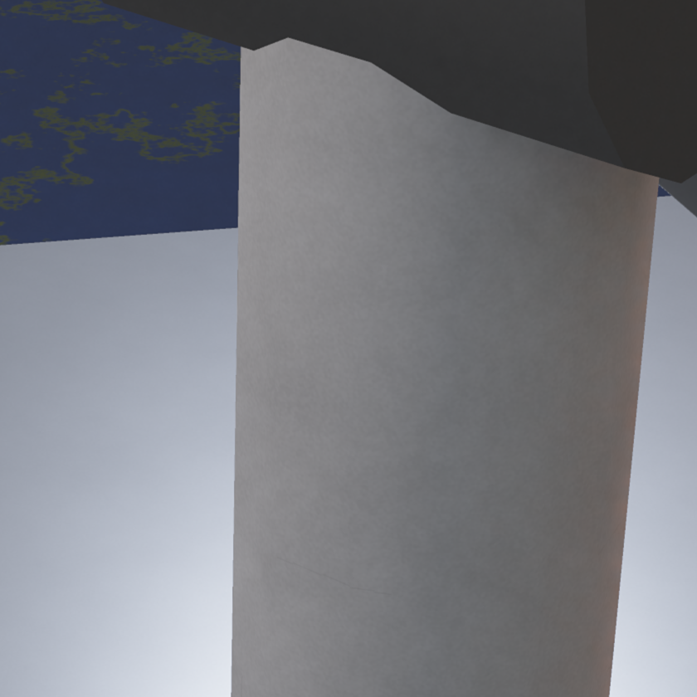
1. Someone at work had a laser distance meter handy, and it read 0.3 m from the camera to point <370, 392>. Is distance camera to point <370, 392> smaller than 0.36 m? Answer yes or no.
yes
